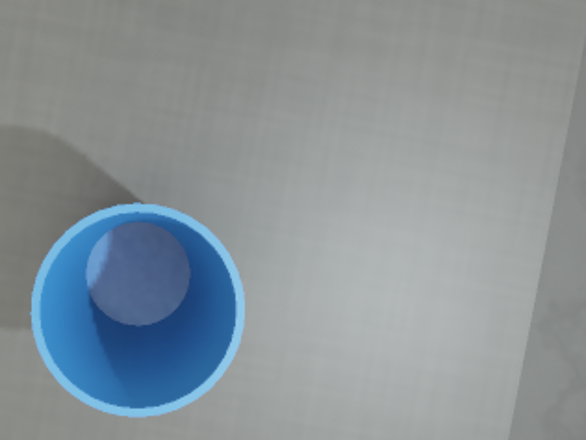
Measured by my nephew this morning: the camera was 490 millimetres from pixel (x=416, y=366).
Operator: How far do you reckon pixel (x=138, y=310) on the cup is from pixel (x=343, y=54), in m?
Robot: 0.15
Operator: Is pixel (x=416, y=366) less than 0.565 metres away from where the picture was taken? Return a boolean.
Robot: True
